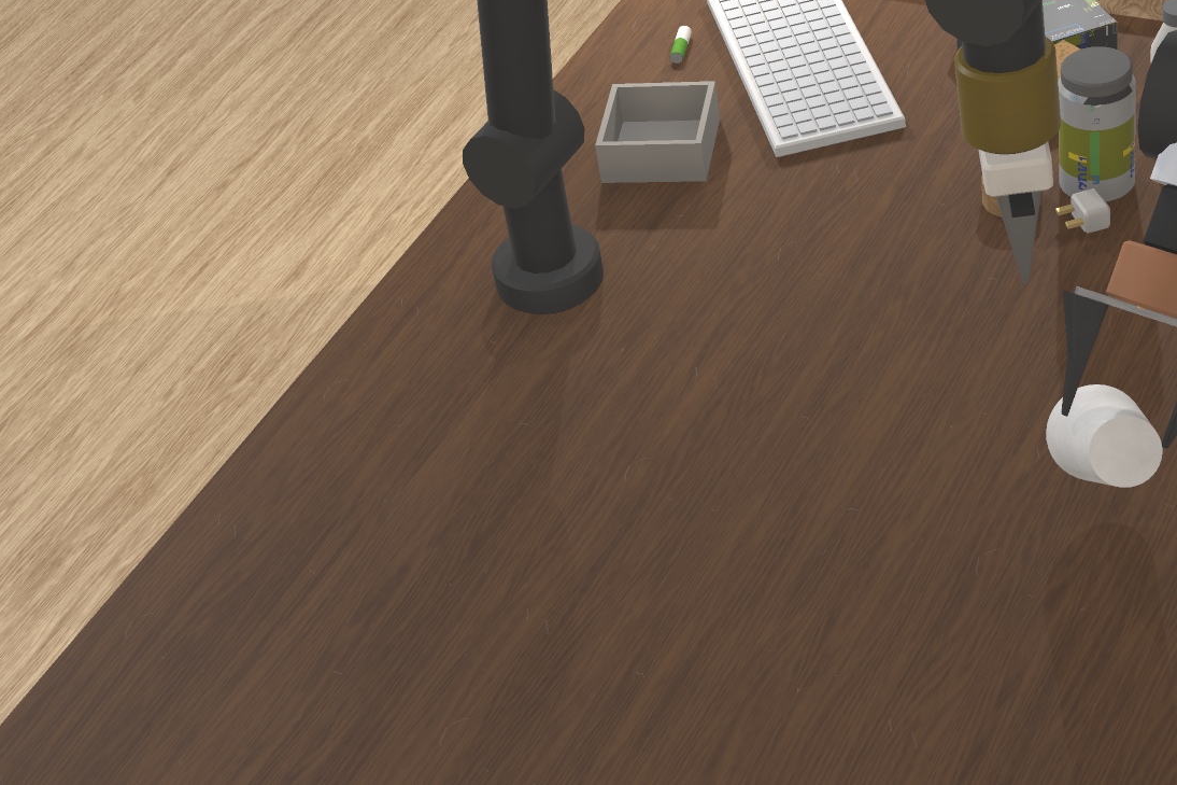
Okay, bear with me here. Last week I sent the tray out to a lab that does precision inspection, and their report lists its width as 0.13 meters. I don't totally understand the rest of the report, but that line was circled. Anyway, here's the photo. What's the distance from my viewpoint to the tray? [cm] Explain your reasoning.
Actual size = 13.0 cm (as stated)
Edge pixels: (598, 133), (716, 131)
Size in the image = sqrt((716 - 598)**2 + (133 - 131)**2) = 118 px
Focal length ~ 2350 px
Distance from the camera = focal length * actual size / size in the image = 2350 * 13.0 / 118 = 258.9 cm
